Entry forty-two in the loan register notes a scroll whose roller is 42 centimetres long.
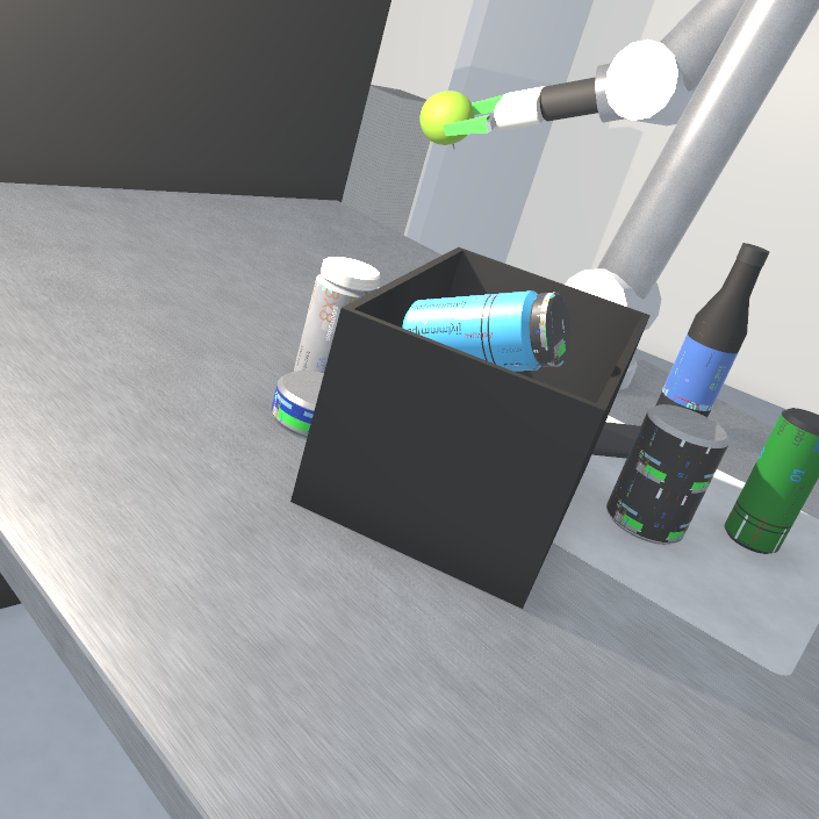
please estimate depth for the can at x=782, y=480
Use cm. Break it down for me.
True span ≈ 13.9 cm
Opposite edges: (745, 547), (816, 414)
Apparent span = √((816 − 745)² + (547 − 414)²) = 151 px
Focal length ≈ 900 px
Depth = focal length × true span ÷ apparent span = 900 × 13.9 ÷ 151 = 82.8 cm
